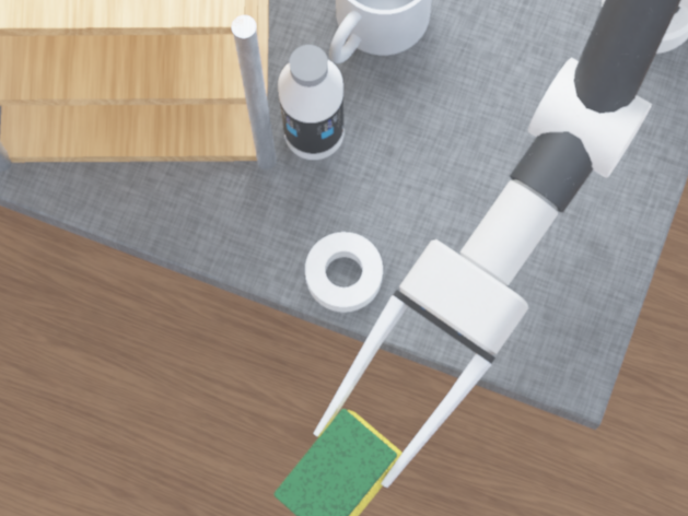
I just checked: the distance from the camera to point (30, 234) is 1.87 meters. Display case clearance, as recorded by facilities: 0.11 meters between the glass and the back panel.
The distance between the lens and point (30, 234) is 1.87 meters.
